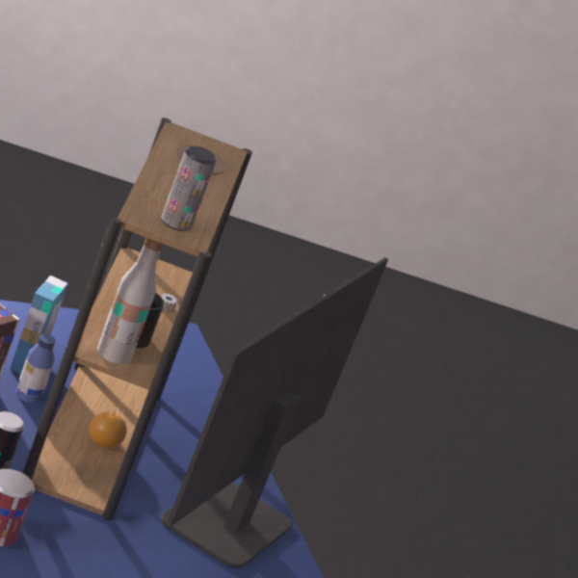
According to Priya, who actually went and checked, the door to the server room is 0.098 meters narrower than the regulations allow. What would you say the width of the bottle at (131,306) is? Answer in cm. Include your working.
Distance: about 388.9 cm
Opposite edges: (116, 294), (149, 307)
Size in the image = sqrt((149 - 116)^2 + (307 - 294)^2) = 35 px
Focal length: about 2370 px
Physical size = distance * size in the image / focal length = 388.9 * 35 / 2370 = 5.7 cm
